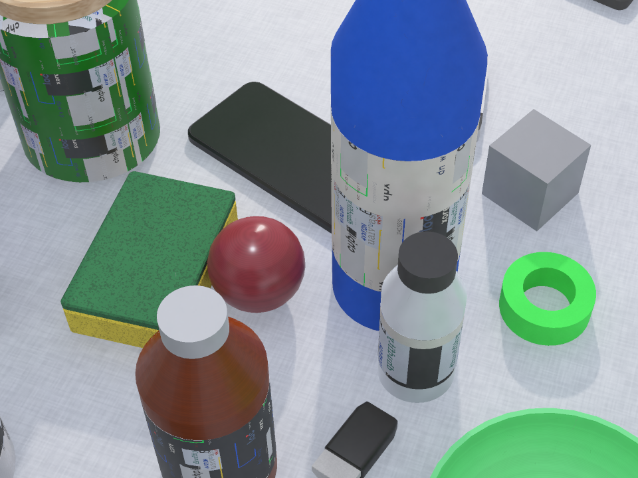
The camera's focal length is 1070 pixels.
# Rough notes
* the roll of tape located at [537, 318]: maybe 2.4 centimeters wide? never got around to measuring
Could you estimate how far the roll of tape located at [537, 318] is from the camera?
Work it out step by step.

True span ≈ 5.5 cm
Endpoints: (502, 287), (592, 310)
Span in the image = sqrt((592 - 502)^2 + (310 - 287)^2) = 93 px
Depth = focal length * true span / span in the image = 1070 * 5.5 / 93 = 63.3 cm
